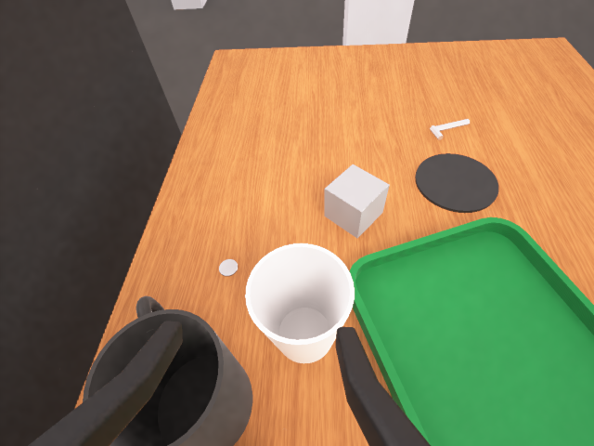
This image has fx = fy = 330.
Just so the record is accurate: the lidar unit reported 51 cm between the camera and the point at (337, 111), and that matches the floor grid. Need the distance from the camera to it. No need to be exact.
51 cm.
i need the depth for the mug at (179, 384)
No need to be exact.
29 cm.
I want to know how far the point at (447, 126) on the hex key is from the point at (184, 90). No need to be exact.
191 cm.
